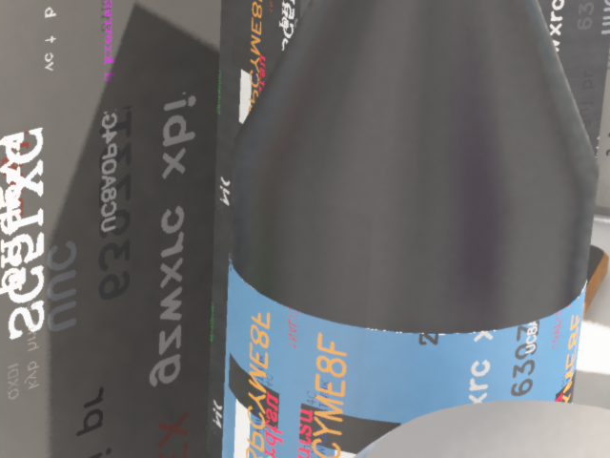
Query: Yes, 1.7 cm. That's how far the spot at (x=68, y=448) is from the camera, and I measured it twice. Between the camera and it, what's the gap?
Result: About 43.9 cm, going by the photo. Is 1.7 cm a typo?
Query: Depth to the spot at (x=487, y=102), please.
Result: 27.3 cm.
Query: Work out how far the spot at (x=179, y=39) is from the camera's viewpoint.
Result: 42.7 cm.
